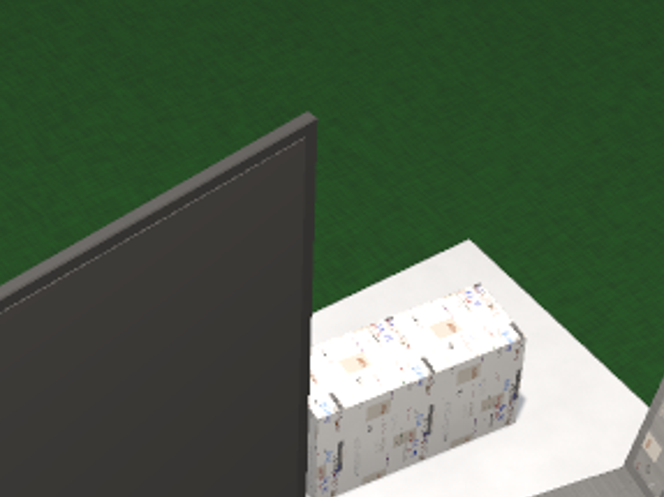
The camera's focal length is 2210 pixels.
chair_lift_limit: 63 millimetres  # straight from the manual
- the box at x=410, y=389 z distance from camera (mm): 1539
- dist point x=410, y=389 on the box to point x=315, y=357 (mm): 71
